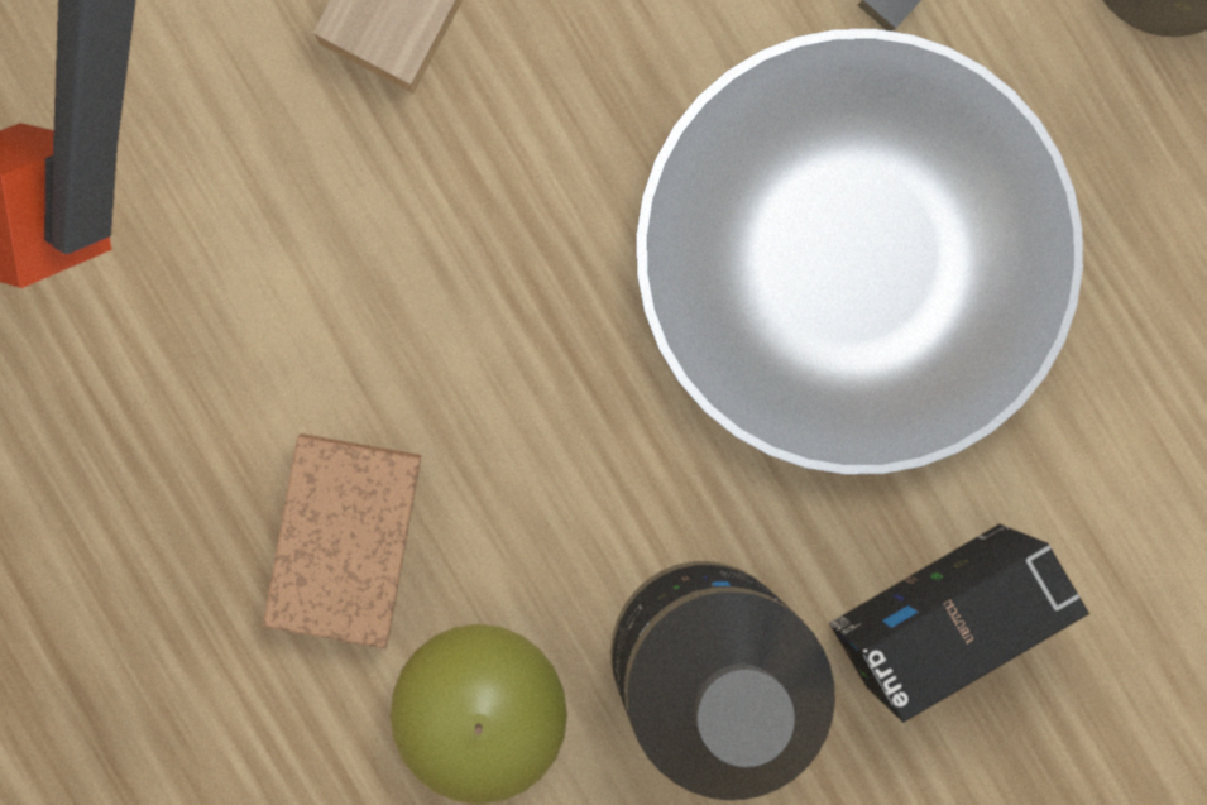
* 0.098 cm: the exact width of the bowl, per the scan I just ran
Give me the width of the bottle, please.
About 7 cm

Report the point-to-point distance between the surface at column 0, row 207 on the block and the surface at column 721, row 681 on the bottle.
About 27 cm

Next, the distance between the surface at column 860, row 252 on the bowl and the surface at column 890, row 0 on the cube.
About 9 cm

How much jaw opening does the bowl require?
0.098 cm can't be right. It looks like about 16 cm.

